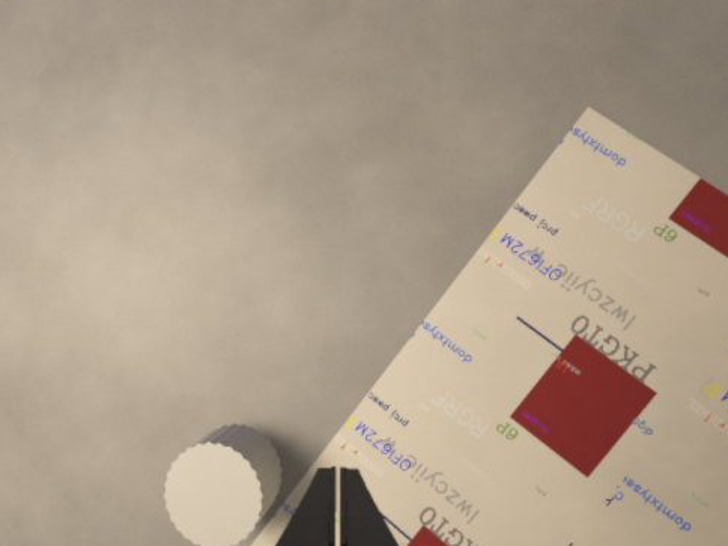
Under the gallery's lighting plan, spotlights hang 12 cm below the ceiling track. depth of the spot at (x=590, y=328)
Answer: 22.3 cm.
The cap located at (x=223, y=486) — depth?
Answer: 21.7 cm.
